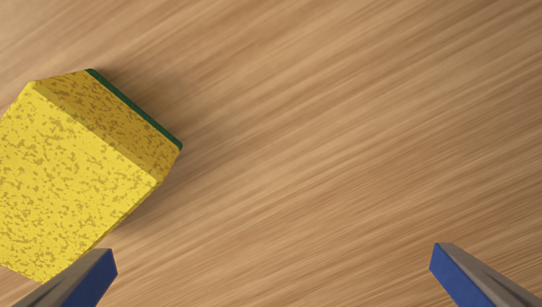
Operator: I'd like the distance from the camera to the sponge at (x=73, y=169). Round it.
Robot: 10 centimetres
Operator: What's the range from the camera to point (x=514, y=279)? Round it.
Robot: 22 centimetres
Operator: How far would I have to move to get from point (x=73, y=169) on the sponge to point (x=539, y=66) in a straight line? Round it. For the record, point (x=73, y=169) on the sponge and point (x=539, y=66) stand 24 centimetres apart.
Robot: 24 centimetres
